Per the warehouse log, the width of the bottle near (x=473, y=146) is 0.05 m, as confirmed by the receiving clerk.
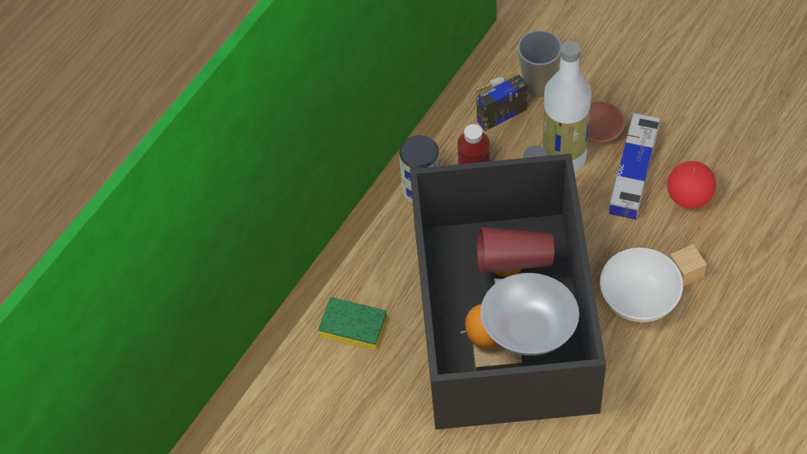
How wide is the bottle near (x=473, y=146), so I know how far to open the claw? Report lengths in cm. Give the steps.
Actual size ≈ 5.0 cm (as stated)
Answer: 5.0 cm
